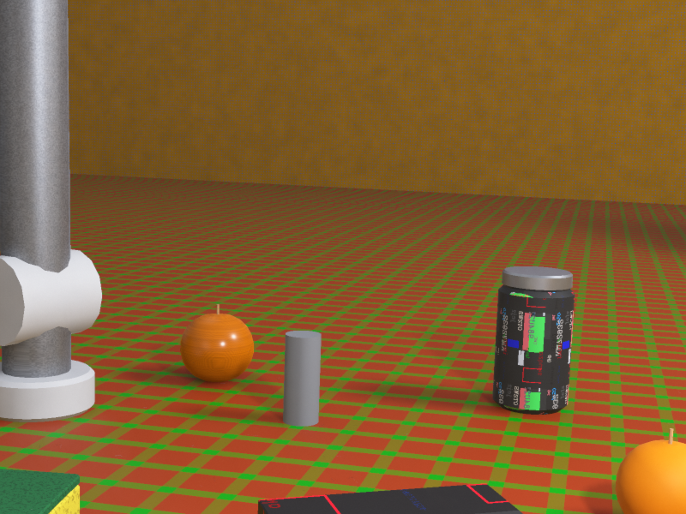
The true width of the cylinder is 3.1 centimeters.
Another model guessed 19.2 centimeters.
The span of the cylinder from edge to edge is 3.1 centimeters.
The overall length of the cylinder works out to 8.3 centimeters.
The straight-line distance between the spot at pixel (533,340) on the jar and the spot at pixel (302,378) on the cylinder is 22 centimeters.
